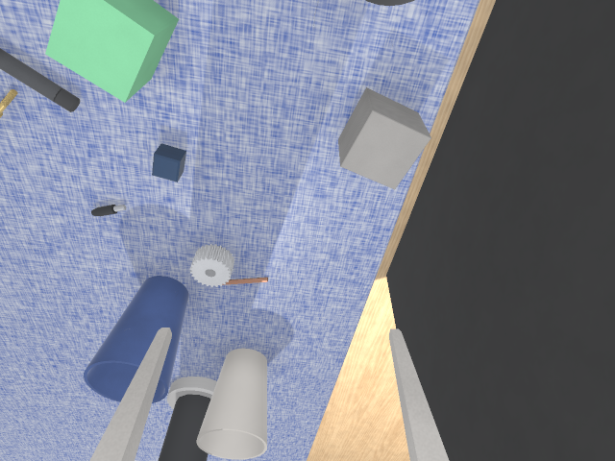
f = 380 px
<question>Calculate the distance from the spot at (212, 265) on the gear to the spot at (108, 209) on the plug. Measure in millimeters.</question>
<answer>111 millimeters.</answer>
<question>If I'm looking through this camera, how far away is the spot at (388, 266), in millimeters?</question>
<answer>1376 millimeters.</answer>
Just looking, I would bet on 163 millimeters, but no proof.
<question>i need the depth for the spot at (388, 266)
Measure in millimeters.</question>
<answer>1376 millimeters.</answer>
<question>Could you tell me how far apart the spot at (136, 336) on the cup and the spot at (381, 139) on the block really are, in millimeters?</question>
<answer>281 millimeters.</answer>
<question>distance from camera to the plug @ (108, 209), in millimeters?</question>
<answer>365 millimeters.</answer>
